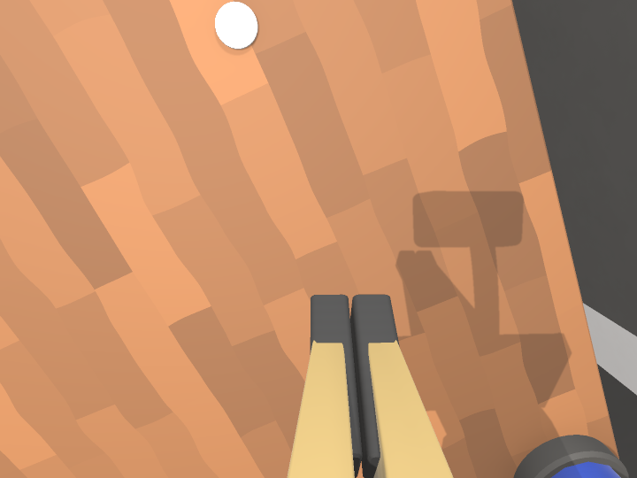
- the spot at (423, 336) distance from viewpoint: 28.9 centimeters
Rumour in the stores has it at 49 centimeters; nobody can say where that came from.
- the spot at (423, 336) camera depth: 28.9 centimeters
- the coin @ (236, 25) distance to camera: 21.9 centimeters
